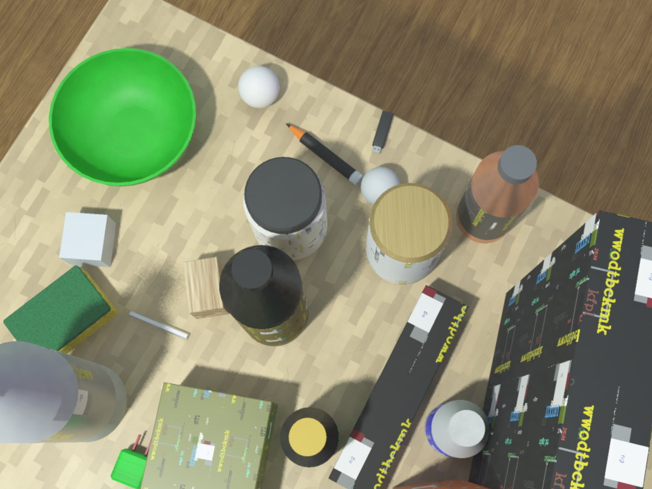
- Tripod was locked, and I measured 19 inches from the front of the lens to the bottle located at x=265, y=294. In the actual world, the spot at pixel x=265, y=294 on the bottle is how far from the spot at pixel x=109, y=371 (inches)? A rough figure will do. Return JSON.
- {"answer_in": 7}
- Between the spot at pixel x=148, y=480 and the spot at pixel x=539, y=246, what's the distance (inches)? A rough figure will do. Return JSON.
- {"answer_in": 13}
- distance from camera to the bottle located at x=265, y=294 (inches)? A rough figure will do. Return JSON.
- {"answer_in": 19}
